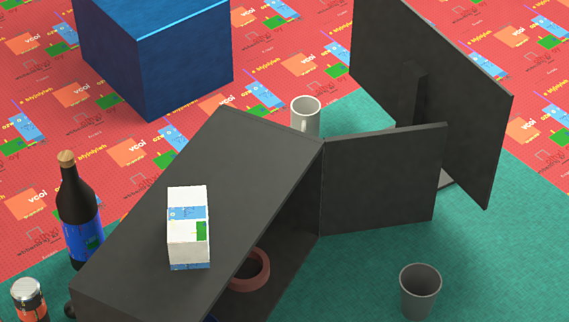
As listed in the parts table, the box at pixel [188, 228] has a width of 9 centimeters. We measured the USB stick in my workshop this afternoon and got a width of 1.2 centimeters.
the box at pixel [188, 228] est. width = 9 centimeters
